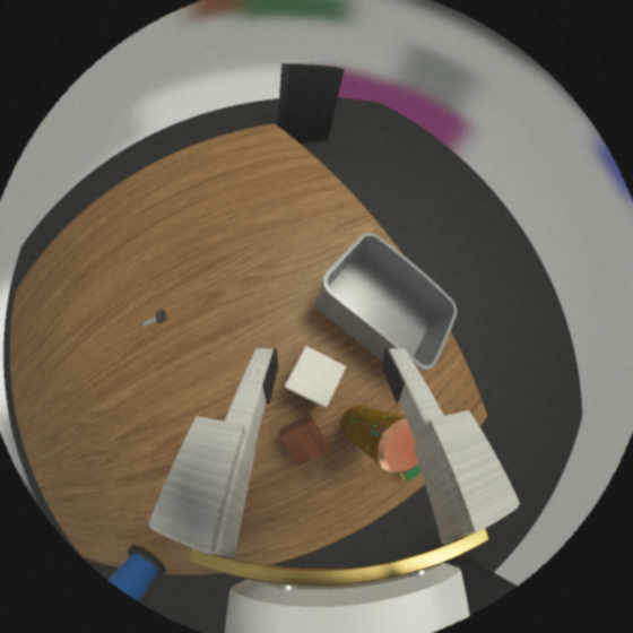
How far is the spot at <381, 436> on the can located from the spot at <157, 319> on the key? approximately 13.4 inches
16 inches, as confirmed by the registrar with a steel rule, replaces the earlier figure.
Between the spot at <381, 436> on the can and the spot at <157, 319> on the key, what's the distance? 16 inches
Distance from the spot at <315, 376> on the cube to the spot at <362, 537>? approximately 72.1 inches
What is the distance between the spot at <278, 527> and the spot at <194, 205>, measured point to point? approximately 28.3 inches
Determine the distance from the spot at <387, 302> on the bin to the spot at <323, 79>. approximately 109.1 inches
